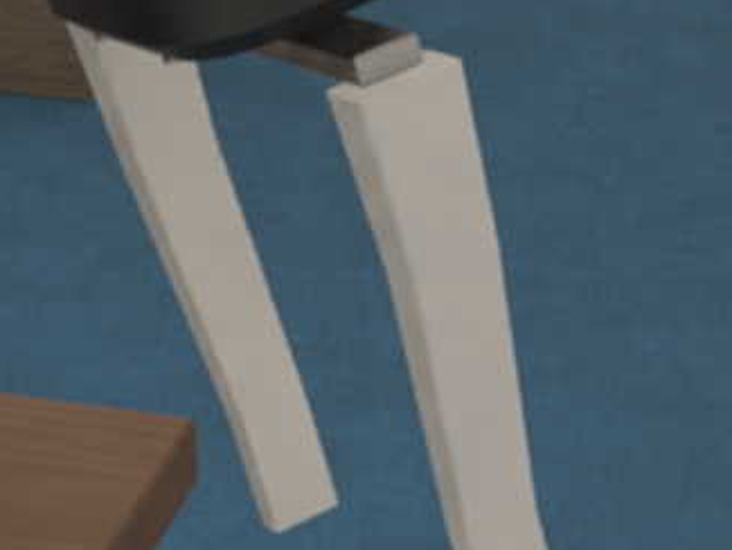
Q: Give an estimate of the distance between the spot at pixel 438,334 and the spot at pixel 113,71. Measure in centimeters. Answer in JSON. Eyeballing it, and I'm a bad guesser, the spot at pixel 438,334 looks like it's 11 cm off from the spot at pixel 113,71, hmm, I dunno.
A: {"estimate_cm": 12.9}
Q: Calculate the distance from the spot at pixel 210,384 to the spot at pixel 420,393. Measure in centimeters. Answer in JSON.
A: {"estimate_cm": 208.2}
